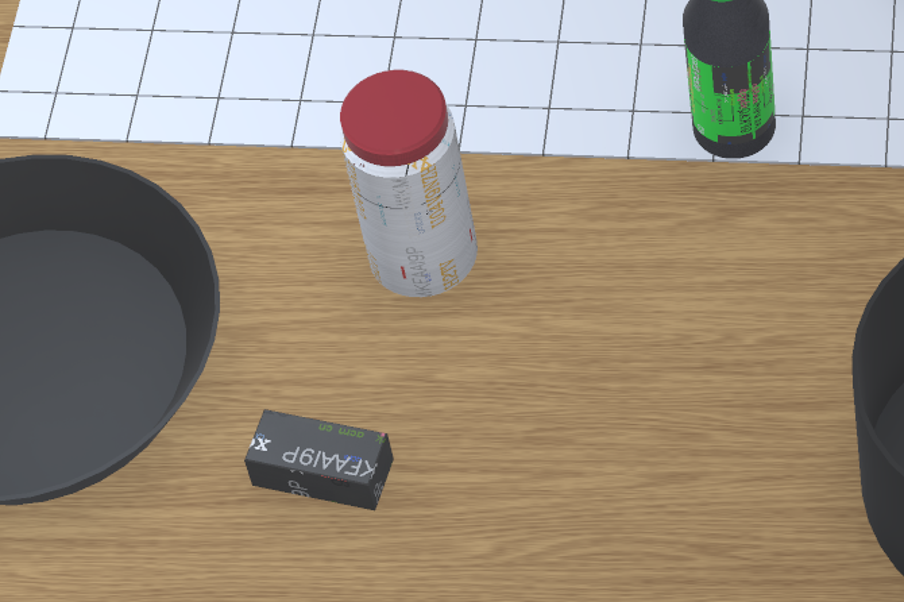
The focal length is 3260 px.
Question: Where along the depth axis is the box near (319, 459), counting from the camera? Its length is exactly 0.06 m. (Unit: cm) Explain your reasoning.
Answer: Actual span ≈ 6.0 cm (from the question)
Edges: (250, 445), (387, 473)
Apparent span = √((387 − 250)² + (473 − 445)²) = 140 px
Depth = focal length × actual span / apparent span = 3260 × 6.0 / 140 = 139.7 cm
